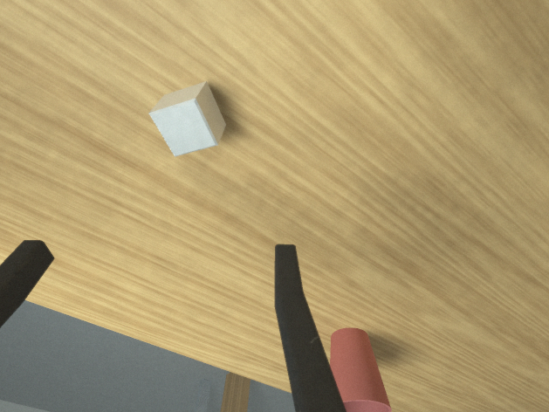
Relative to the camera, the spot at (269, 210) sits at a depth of 27.8 cm.
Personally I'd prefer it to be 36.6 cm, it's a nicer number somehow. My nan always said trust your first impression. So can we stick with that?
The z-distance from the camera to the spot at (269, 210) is 27.8 cm.
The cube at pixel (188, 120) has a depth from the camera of 19.1 cm.
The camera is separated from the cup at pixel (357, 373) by 34.9 cm.
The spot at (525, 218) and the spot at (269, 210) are 22.1 cm apart.
